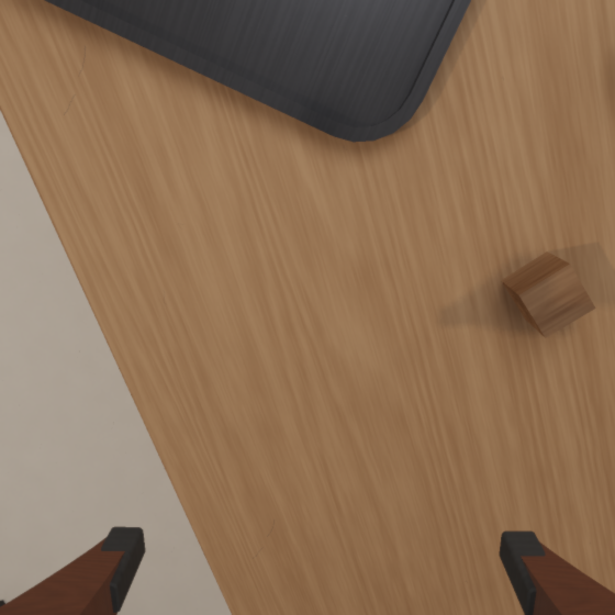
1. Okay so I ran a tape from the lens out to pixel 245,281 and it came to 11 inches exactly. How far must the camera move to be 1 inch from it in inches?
10 inches
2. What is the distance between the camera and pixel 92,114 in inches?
10.1 inches
